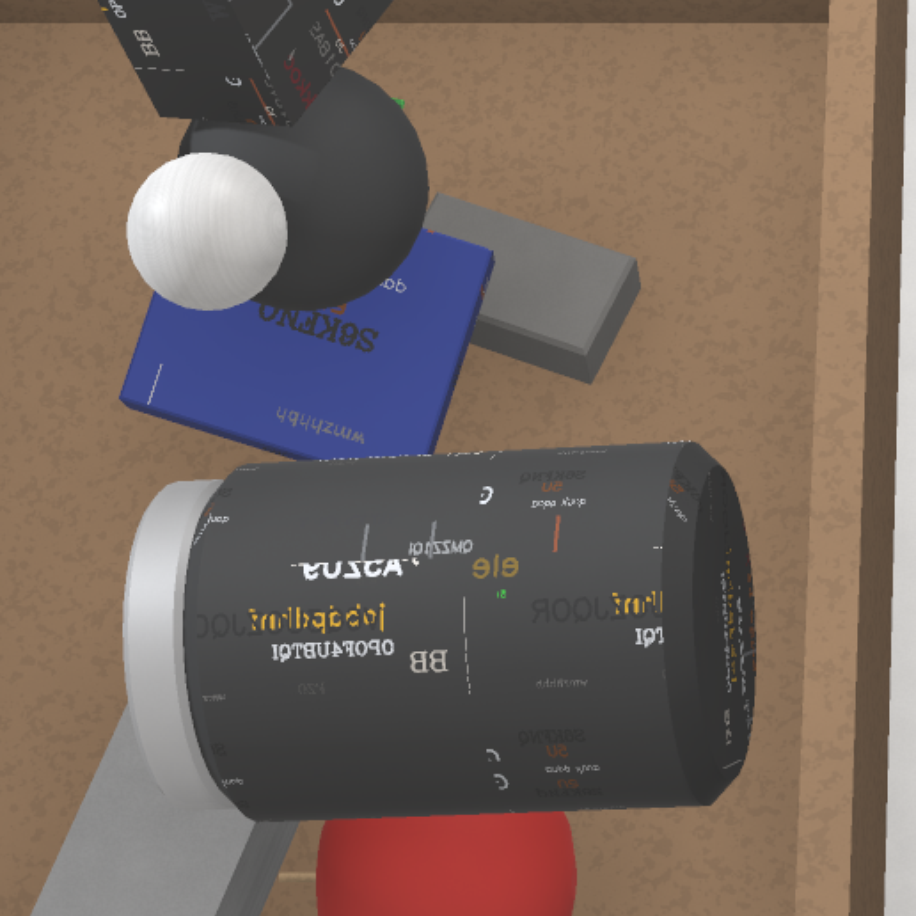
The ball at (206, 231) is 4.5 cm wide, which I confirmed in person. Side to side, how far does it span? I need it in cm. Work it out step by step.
Physical size = 4.5 cm, as given
So the width is 4.5 cm.
